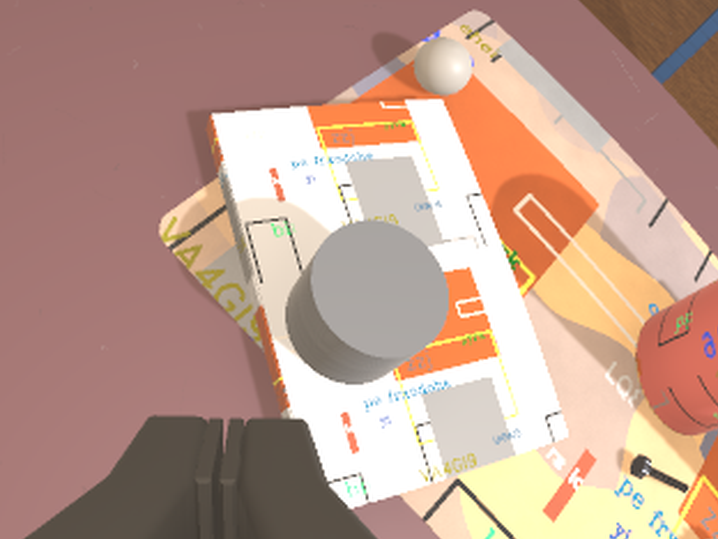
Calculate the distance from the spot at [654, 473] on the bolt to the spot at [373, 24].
Somewhere around 11.6 in.
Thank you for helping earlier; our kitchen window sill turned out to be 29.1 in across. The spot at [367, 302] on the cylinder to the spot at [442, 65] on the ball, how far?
Estimated: 6.4 in.
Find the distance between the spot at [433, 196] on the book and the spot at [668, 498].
Straight line: 8 in.
